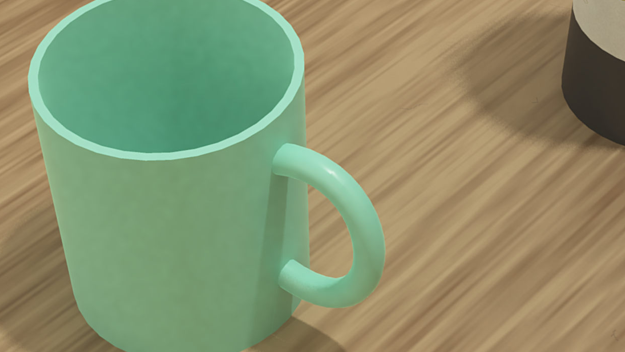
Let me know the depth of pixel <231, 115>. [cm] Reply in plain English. Along the camera's viewing axis, pixel <231, 115> is 47.1 cm out.
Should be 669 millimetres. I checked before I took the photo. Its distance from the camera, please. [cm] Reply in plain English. The range from the camera to pixel <231, 115> is 66.9 cm.
